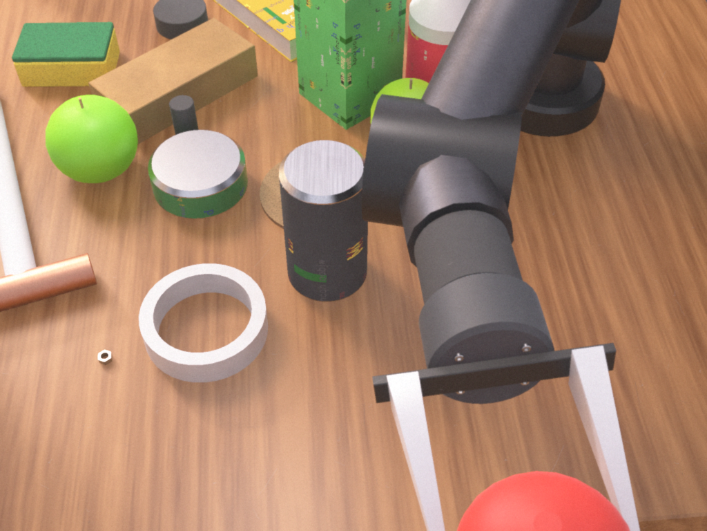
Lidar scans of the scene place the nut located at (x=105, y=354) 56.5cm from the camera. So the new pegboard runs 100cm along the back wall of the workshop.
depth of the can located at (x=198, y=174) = 63.1cm
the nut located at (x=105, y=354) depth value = 56.5cm
